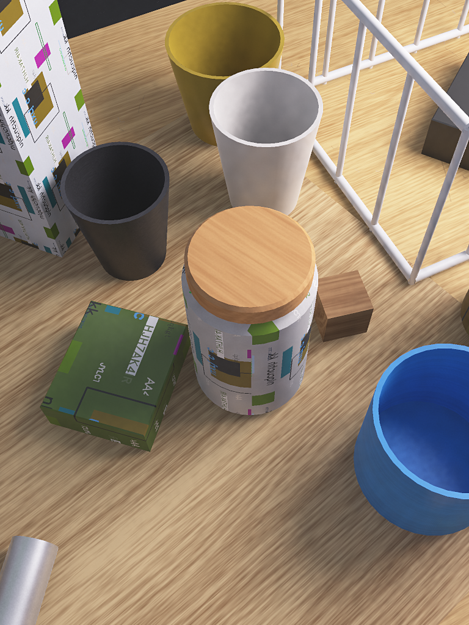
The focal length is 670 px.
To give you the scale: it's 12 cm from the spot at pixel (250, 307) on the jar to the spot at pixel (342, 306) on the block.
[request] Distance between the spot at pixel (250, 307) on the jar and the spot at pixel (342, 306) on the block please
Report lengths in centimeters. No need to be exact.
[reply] 12 cm
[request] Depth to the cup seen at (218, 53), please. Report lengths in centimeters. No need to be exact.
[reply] 52 cm
